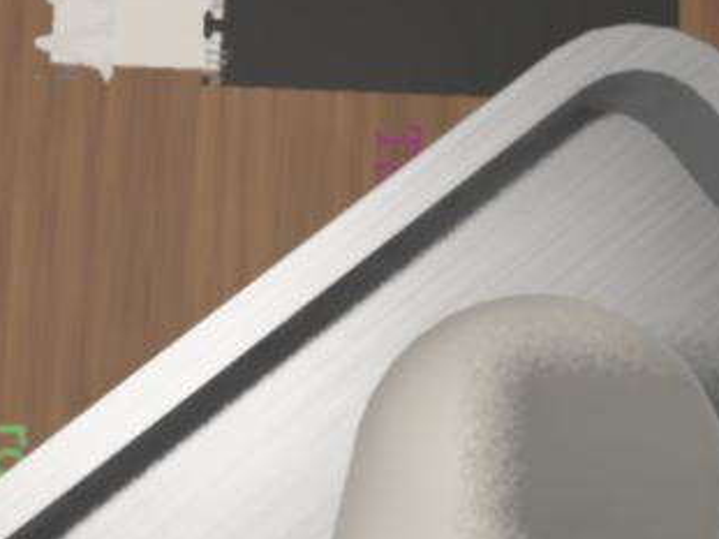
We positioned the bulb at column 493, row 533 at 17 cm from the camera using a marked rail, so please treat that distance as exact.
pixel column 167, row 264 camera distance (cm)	23.5
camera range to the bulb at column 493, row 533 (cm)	17
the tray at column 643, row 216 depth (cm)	23.4
